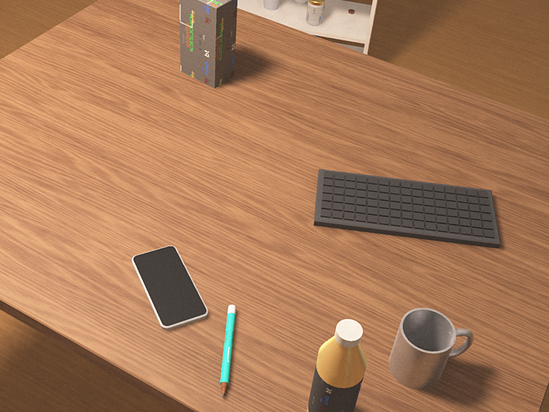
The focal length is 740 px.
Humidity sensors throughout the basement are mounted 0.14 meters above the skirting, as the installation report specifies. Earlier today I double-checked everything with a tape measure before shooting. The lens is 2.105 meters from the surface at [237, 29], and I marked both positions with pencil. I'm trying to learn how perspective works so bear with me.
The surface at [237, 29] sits 2.105 meters from the camera.
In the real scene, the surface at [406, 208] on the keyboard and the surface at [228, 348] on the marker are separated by 0.522 meters, point to point.
